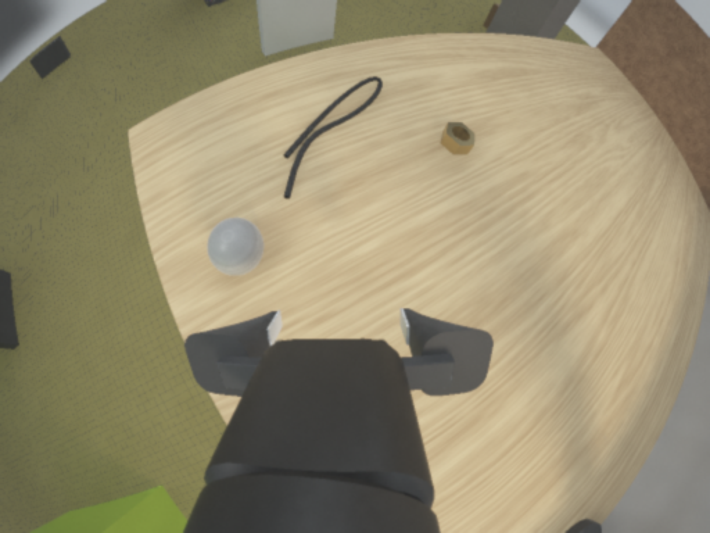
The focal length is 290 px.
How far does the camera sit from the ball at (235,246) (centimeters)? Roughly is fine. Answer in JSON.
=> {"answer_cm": 18}
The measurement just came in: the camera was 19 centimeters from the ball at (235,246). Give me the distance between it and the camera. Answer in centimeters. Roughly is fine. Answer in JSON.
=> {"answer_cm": 19}
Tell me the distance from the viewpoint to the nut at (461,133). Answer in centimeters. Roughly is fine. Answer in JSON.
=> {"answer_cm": 29}
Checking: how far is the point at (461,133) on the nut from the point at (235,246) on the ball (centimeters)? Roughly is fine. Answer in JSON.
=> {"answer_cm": 27}
